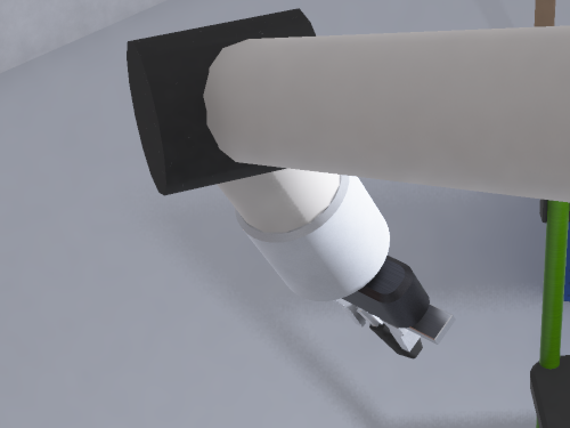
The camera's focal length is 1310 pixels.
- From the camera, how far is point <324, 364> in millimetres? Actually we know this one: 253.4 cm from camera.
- 2534 mm from the camera.
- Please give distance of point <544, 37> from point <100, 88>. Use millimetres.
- I get 3248 mm.
